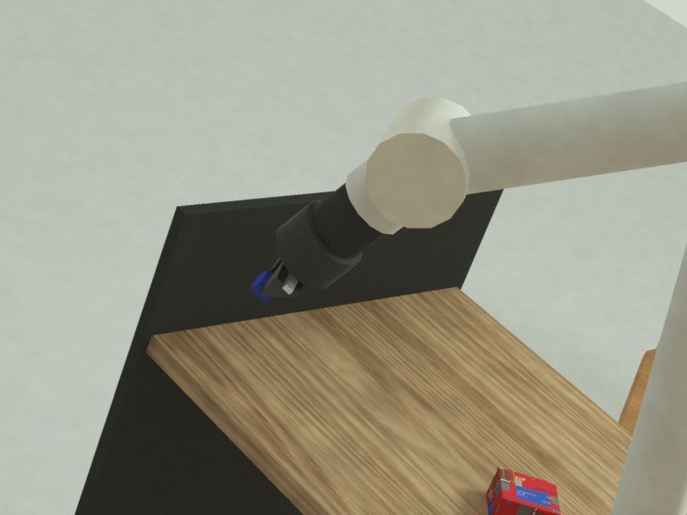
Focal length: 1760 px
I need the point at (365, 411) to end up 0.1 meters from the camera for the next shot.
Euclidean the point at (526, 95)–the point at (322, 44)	0.75 meters.
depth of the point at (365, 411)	2.22 meters.
